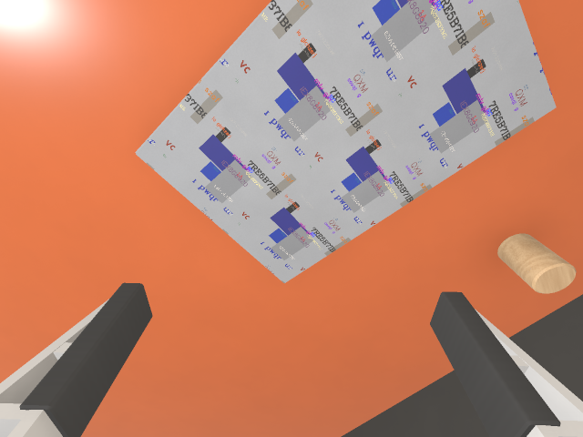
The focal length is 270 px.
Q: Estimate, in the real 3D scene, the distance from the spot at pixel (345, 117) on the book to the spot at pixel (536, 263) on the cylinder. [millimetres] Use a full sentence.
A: In the real scene, the spot at pixel (345, 117) on the book and the spot at pixel (536, 263) on the cylinder are separated by 169 millimetres, point to point.
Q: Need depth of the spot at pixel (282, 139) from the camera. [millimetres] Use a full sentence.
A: The camera is separated from the spot at pixel (282, 139) by 171 millimetres.
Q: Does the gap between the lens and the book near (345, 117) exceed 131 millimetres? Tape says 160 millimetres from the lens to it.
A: Yes
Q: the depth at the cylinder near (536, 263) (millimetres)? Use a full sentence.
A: The camera is separated from the cylinder near (536, 263) by 186 millimetres.
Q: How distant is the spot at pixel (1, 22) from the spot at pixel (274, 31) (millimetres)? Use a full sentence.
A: The segment joining the spot at pixel (274, 31) and the spot at pixel (1, 22) has a length of 147 millimetres.
